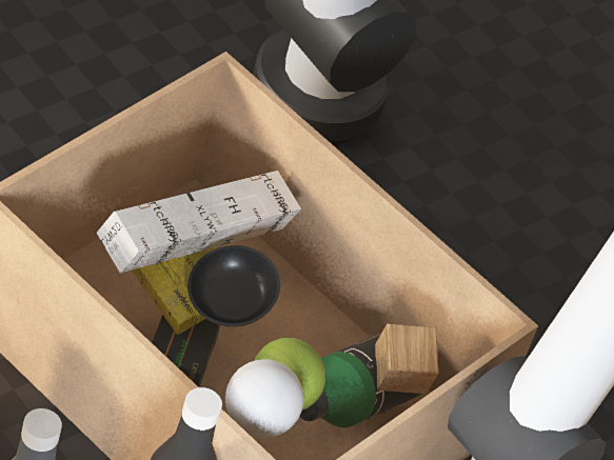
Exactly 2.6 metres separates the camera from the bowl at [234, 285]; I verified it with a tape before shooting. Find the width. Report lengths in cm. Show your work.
Depth = 260.0 cm, as given
Endpoints: (187, 286), (279, 286)
Size in pixels = 279 - 187 = 92 px
Focal length ≈ 2850 px
True size = depth * size in pixels / focal length = 260.0 * 92 / 2850 = 8.4 cm
